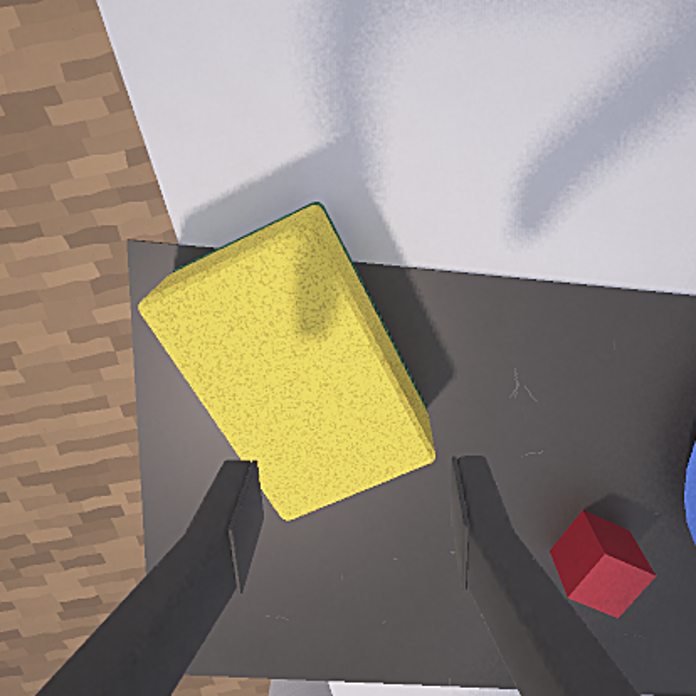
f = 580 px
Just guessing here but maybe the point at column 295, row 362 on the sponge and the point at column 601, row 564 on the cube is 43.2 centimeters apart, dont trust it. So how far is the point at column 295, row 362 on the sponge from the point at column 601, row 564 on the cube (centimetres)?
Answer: 16.6 centimeters
